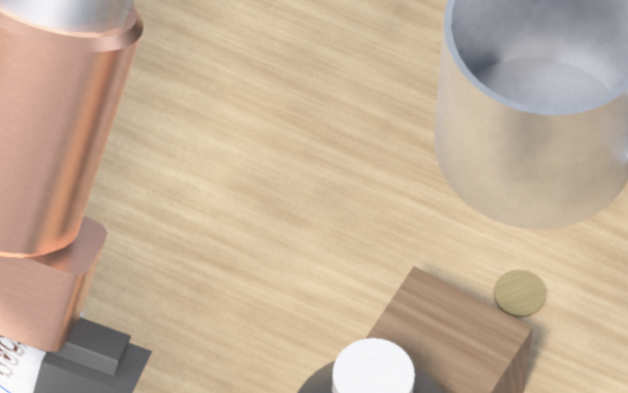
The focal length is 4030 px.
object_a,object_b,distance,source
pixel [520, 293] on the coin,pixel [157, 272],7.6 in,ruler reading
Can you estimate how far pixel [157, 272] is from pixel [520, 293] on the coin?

7.6 in.

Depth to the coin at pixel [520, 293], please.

Roughly 84.2 in.

